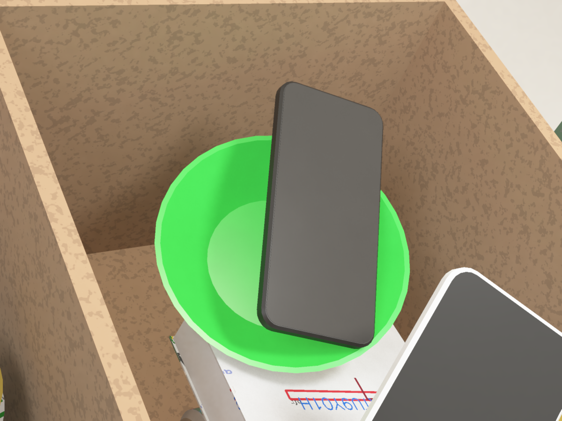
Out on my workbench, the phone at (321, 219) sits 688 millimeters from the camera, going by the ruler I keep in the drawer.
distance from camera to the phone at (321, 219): 688 millimeters
